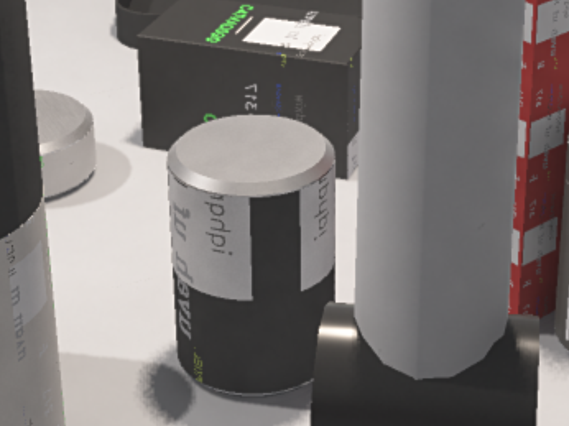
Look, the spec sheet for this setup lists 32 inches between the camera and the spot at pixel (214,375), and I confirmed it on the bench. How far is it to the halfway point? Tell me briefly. That would be 16 inches.
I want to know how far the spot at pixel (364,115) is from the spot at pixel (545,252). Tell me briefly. It comes to 16.2 inches.
